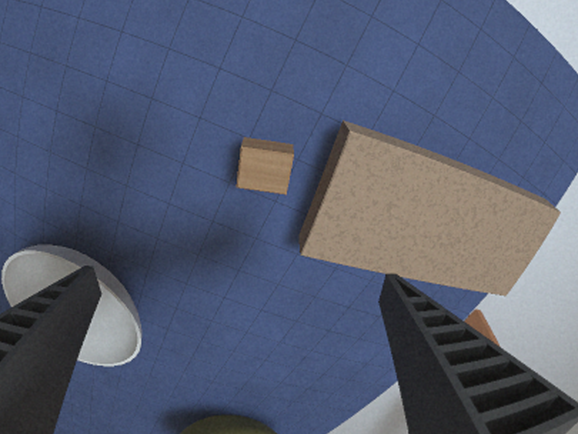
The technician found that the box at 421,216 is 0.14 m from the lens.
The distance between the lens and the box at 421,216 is 0.14 m.
